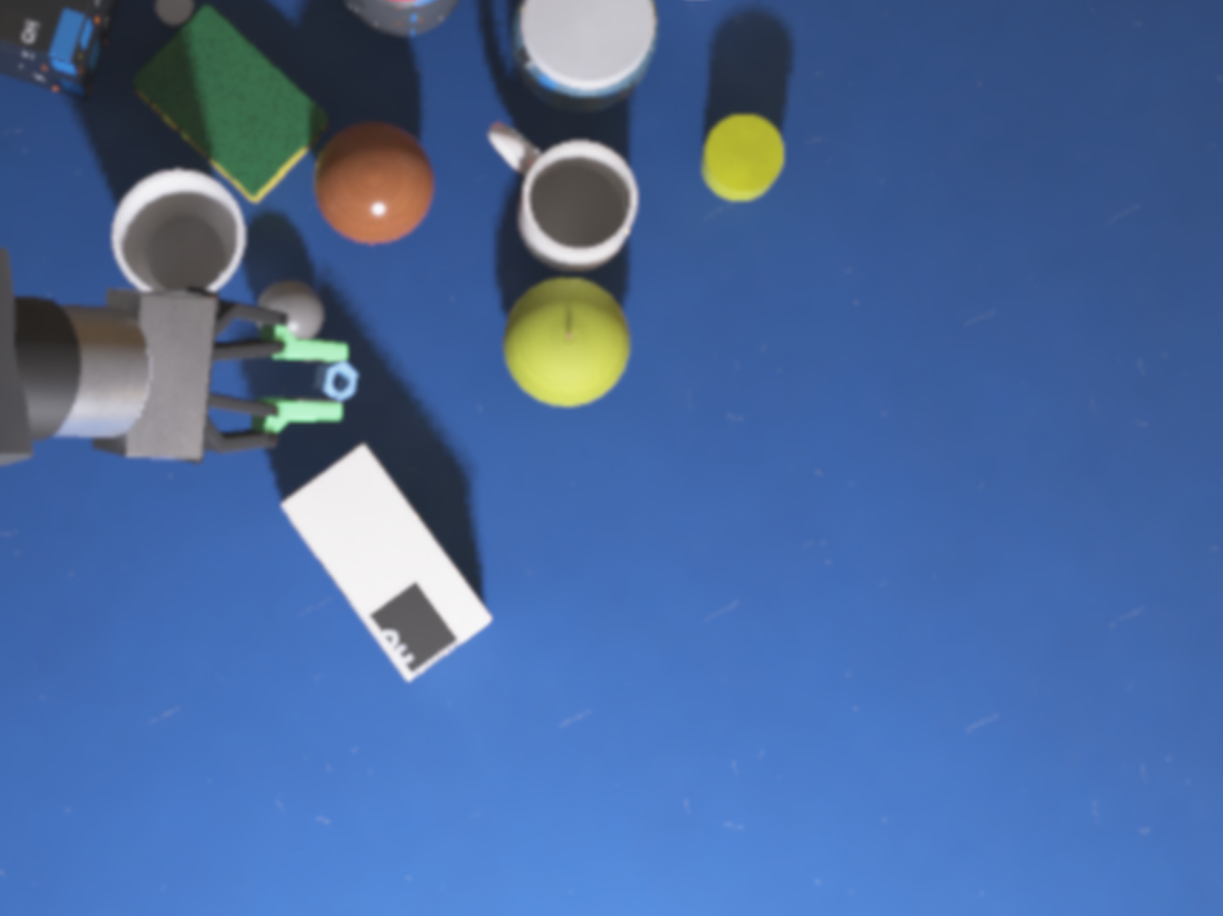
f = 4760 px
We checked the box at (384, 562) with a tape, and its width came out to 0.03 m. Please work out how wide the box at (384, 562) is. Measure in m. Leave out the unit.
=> 0.03
